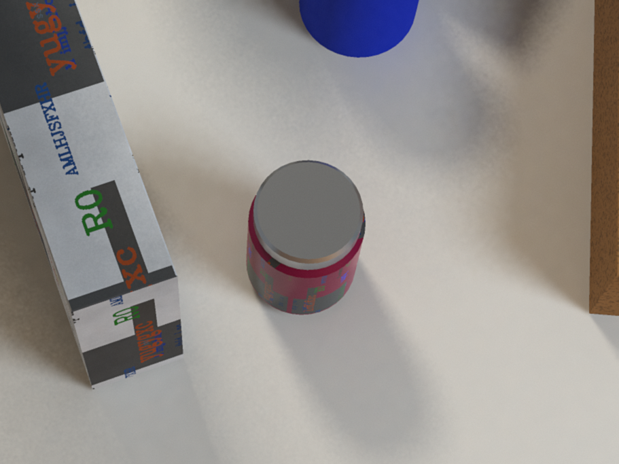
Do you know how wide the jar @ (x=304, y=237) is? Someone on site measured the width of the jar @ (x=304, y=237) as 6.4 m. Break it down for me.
6.4 m can't be right, so I'll go by the picture.
Distance ≈ 96.9 cm
Edges: (248, 223), (360, 251)
Apparent size = sqrt((360 - 248)^2 + (251 - 223)^2) = 115 px
Focal length ≈ 1730 px
True size = distance * apparent size / focal length = 96.9 * 115 / 1730 = 6.4 cm
